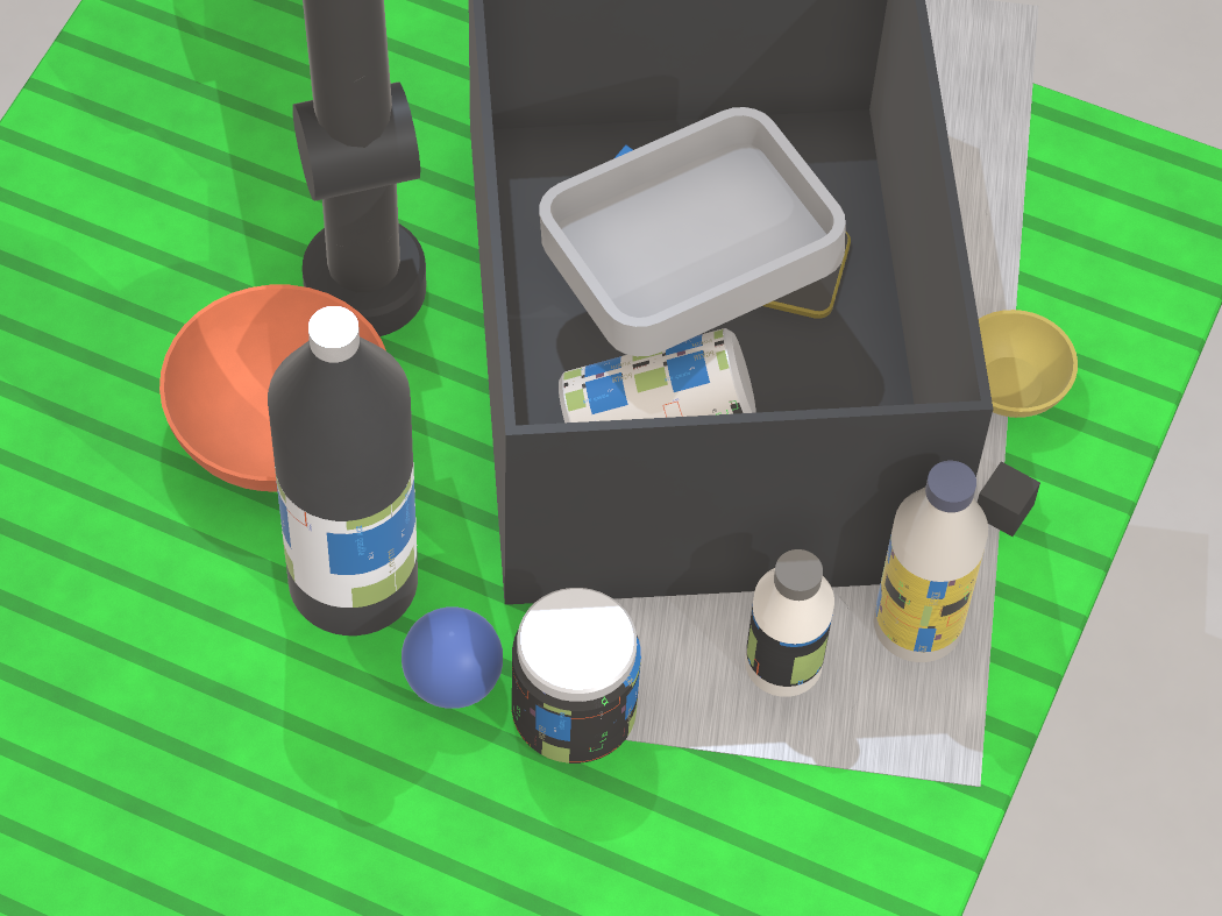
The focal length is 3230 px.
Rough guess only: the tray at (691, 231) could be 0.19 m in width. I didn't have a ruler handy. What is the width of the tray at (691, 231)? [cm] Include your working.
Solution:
Distance: about 217.0 cm
Edge pixels: (570, 285), (814, 174)
Apparent span = sqrt((814 - 570)^2 + (285 - 174)^2) = 268 px
True span = distance * apparent span / focal length = 217.0 * 268 / 3230 = 18.0 cm
